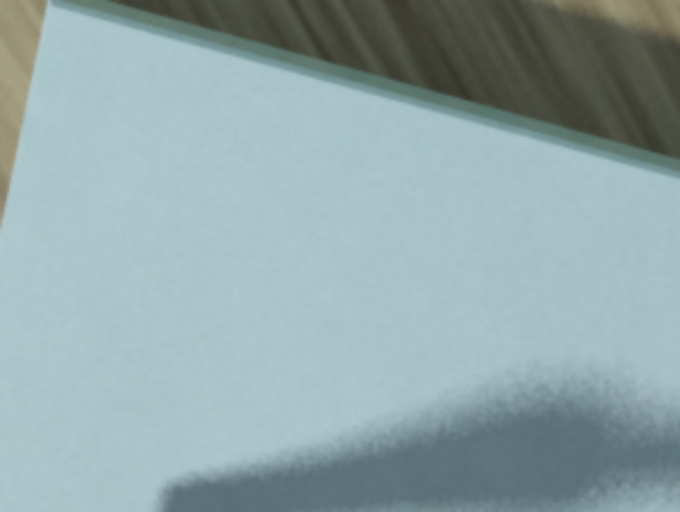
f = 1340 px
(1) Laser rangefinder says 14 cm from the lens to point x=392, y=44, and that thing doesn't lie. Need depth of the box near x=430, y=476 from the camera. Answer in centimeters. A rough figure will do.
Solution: 13 cm
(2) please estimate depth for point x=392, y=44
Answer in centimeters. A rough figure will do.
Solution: 14 cm
